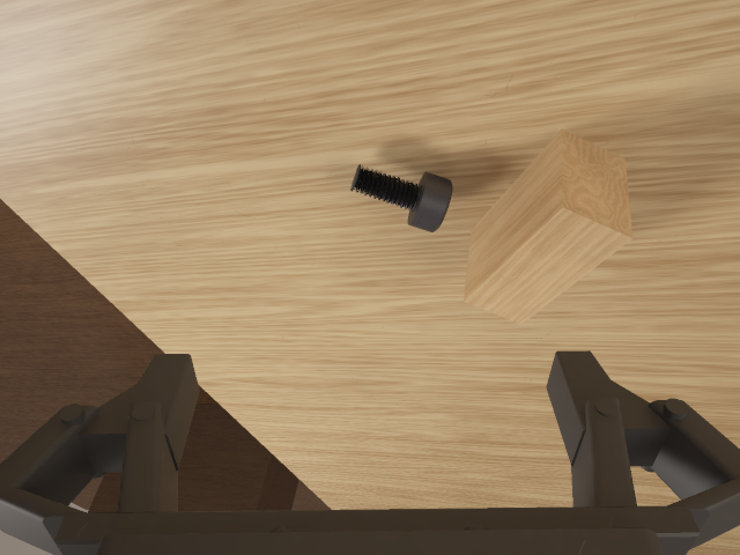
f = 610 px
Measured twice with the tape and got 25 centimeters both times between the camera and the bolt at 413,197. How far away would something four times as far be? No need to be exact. That comes to 100 centimeters.
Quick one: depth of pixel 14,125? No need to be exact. The camera is separated from pixel 14,125 by 28 centimeters.
